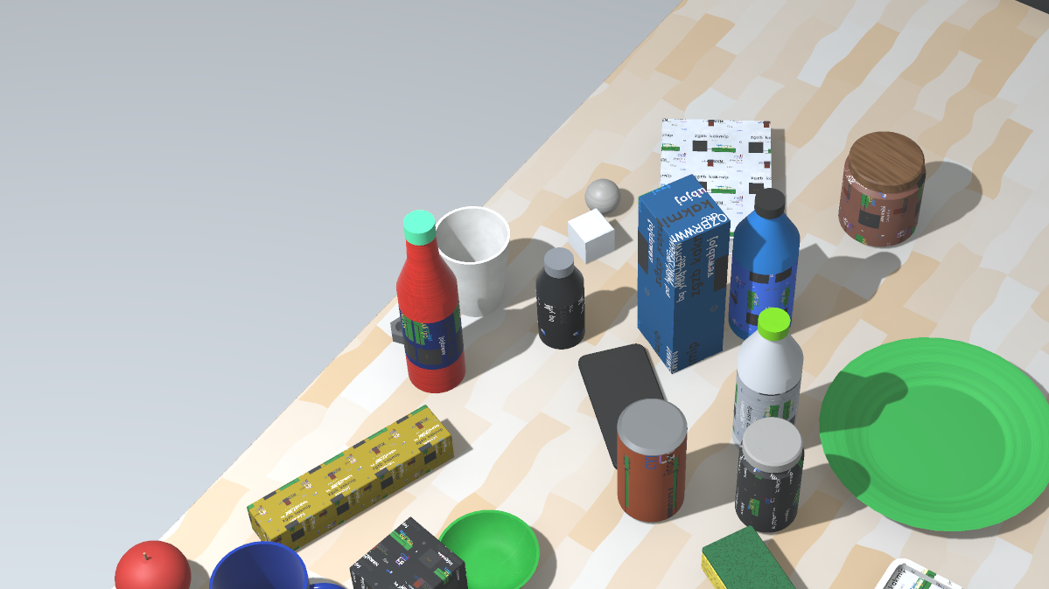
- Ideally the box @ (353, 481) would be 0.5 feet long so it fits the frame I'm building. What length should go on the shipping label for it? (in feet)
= 0.7
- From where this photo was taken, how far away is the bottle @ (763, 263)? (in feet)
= 6.4
